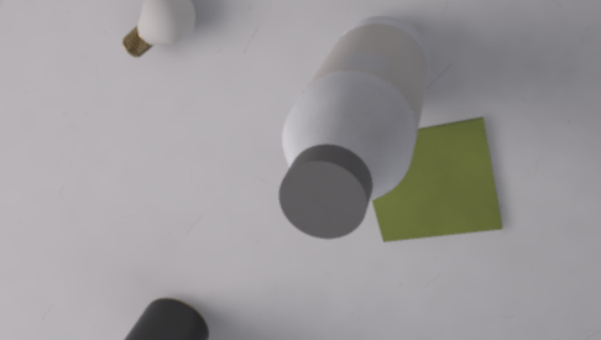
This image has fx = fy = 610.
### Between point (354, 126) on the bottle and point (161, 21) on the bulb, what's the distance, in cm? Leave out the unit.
14.6

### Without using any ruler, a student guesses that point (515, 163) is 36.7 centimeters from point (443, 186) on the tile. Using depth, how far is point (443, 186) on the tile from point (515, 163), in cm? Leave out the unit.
3.8

